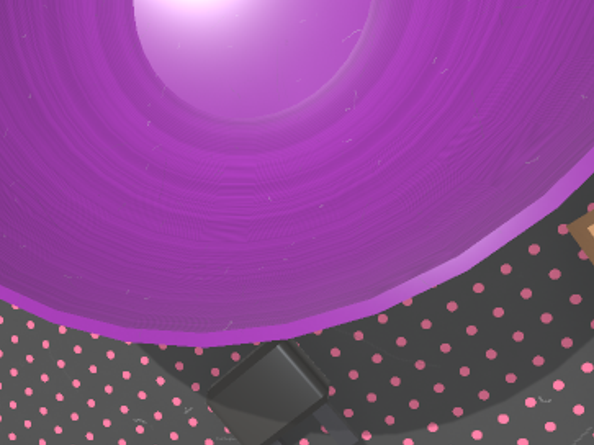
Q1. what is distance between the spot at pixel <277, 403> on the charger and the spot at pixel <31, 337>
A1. around 103 mm

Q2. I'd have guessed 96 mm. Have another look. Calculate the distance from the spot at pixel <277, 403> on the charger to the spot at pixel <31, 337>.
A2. around 103 mm

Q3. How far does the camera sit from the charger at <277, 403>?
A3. around 170 mm

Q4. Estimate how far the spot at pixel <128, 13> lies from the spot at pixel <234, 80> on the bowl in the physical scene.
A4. around 44 mm

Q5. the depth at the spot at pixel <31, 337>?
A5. around 194 mm

